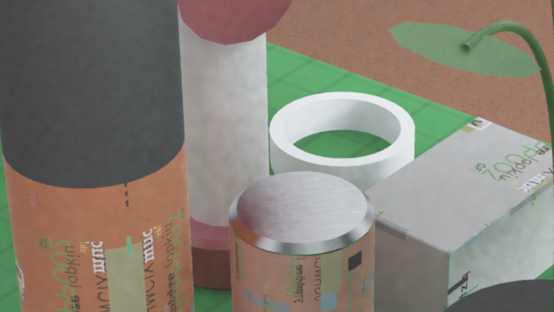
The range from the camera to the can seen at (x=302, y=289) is 83 centimetres.
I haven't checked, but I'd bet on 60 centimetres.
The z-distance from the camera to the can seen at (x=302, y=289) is 83 centimetres.
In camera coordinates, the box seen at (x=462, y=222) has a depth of 91 centimetres.
